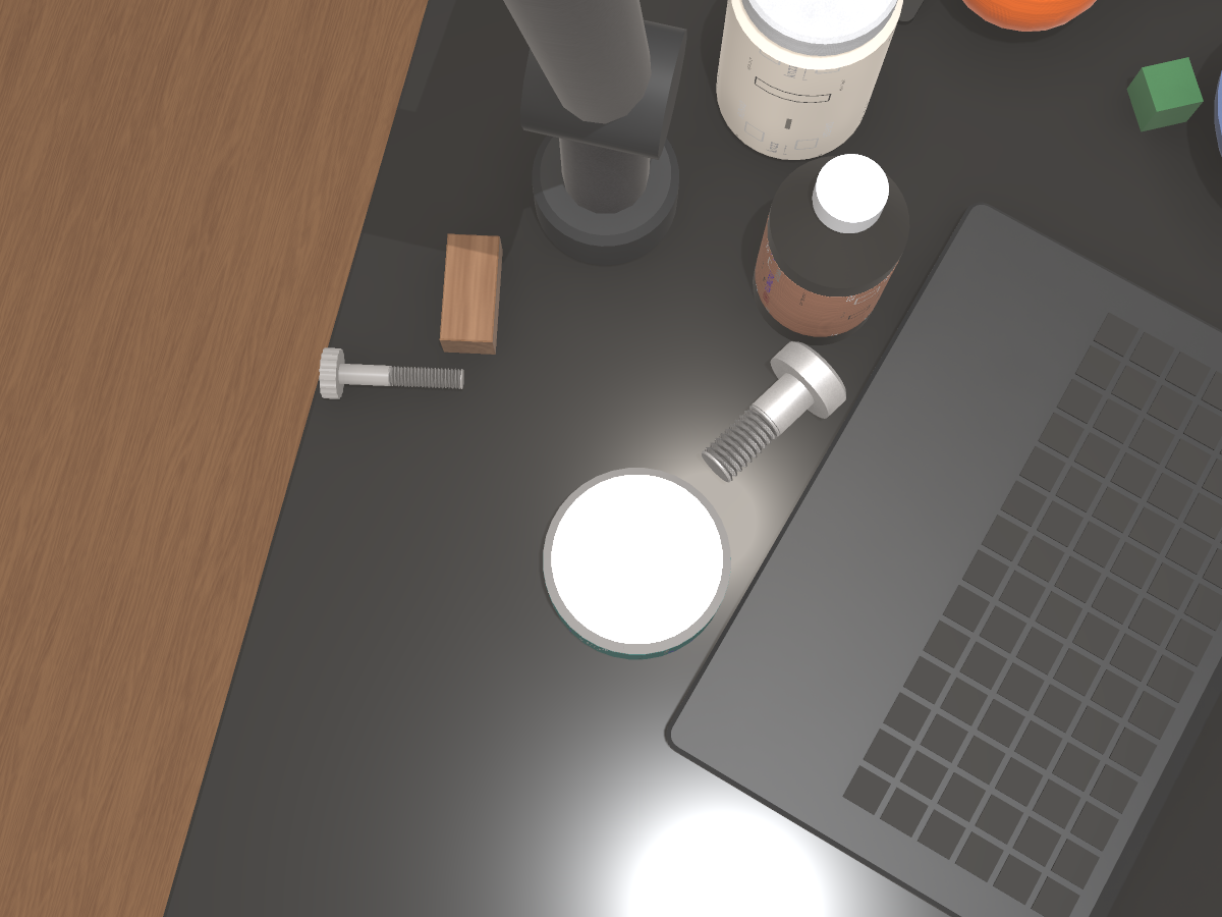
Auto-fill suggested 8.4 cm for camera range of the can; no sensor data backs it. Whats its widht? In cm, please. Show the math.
Depth ≈ 72.2 cm
Edge pixels: (543, 563), (730, 563)
Apparent size = 730 − 543 = 187 px
Focal length ≈ 1610 px
True size = depth × apparent size ÷ focal length = 72.2 × 187 ÷ 1610 = 8.4 cm
